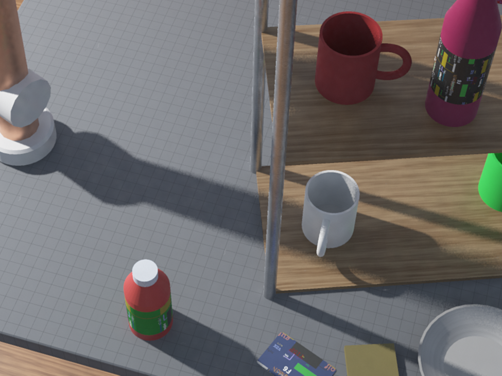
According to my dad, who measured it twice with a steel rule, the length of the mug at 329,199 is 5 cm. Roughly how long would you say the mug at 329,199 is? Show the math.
Actual size ≈ 5.0 cm, as given
Answer: 5.0 cm
